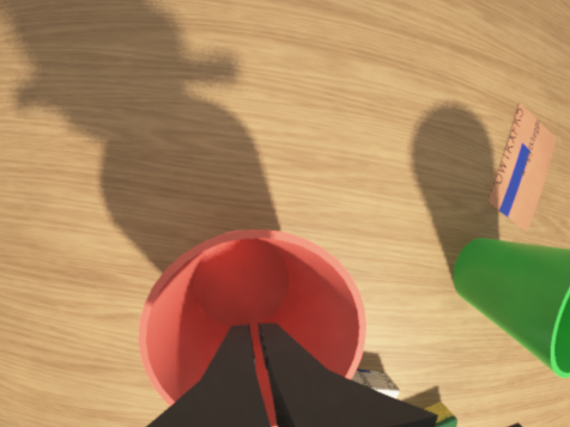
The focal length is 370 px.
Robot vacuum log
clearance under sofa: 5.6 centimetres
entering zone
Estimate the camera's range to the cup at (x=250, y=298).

approximately 22 centimetres

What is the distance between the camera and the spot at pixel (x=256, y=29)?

approximately 20.7 centimetres

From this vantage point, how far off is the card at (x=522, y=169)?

approximately 25.2 centimetres

